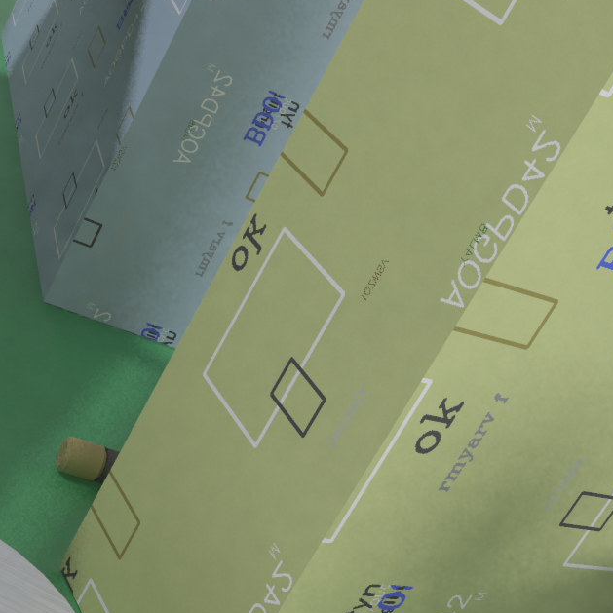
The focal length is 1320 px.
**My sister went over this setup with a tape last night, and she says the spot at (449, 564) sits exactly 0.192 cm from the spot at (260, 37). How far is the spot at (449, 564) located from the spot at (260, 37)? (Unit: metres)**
Roughly 0.192 metres. The 0.192 cm figure must have the wrong number or unit.

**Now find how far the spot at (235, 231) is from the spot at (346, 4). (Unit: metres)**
About 0.078 metres, straight-line.

